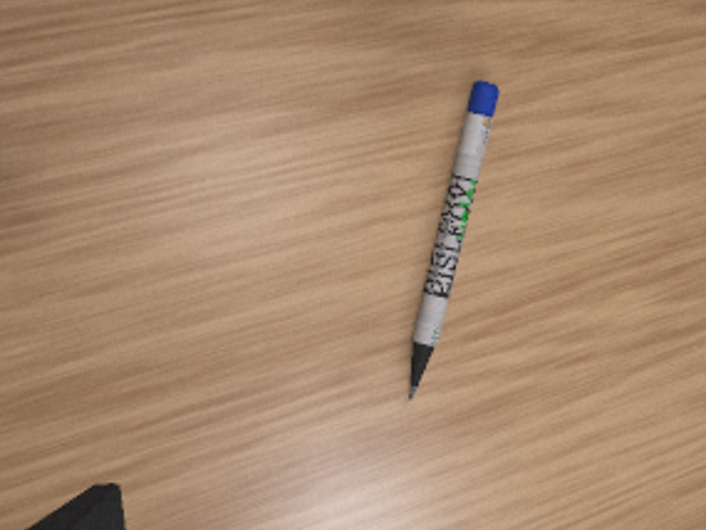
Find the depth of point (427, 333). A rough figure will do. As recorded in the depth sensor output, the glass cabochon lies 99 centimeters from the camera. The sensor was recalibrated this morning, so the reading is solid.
around 23 centimeters
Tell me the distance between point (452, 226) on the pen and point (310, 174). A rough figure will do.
around 4 centimeters
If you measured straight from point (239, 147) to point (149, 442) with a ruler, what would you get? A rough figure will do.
around 9 centimeters
